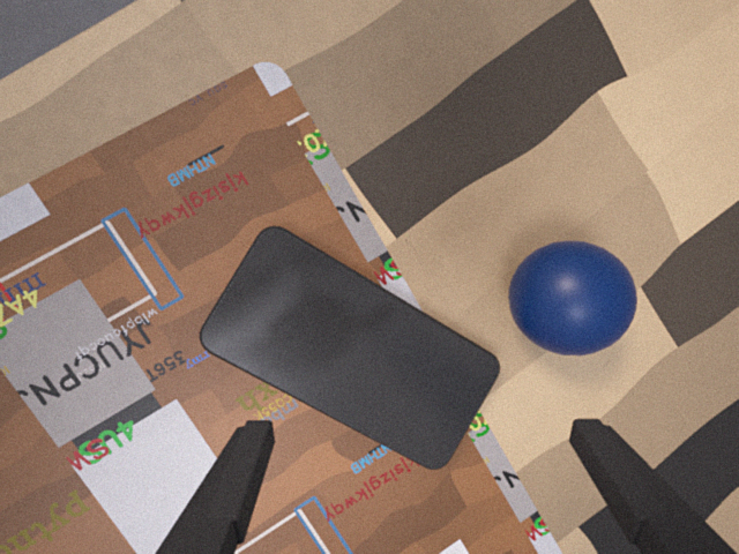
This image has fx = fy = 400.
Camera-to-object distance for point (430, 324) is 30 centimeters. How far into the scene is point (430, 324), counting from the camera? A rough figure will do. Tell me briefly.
Point (430, 324) is at a depth of 30 centimeters.

